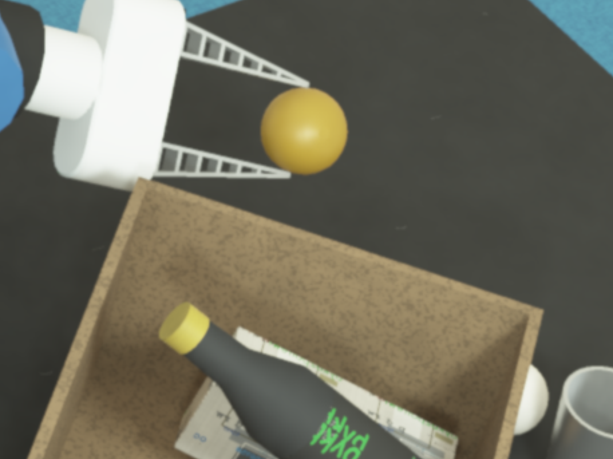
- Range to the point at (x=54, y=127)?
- Around 280 cm.
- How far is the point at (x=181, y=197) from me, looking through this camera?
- Around 252 cm.
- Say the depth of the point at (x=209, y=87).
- Around 289 cm.
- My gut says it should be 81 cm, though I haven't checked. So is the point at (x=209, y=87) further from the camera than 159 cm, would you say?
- Yes.
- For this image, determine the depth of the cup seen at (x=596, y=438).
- Around 256 cm.
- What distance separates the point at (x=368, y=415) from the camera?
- Around 250 cm.
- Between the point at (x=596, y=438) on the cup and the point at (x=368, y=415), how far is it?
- Around 18 cm.
